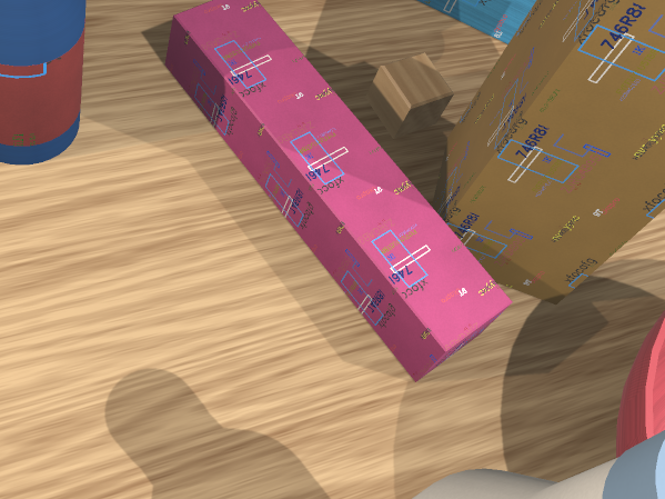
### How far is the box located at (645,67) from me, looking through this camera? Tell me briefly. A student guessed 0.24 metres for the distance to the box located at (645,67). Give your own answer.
That's 0.306 metres.

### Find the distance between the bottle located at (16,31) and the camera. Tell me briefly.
I'd say 0.331 metres.

